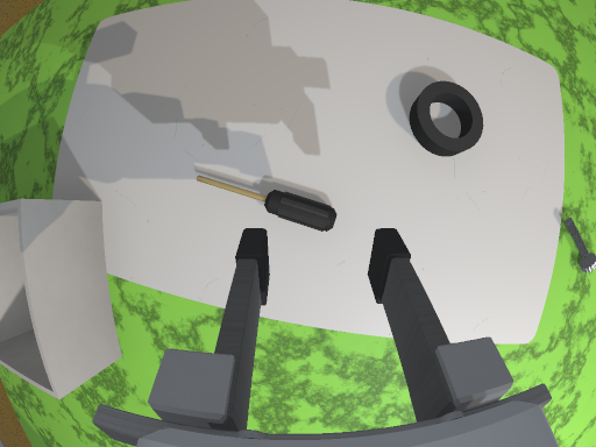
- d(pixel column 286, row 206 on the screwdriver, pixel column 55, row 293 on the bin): 17.8 cm
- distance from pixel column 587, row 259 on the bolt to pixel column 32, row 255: 42.5 cm
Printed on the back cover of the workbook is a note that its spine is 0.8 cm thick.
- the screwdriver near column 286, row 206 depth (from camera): 17.4 cm
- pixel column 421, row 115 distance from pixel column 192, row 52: 18.2 cm
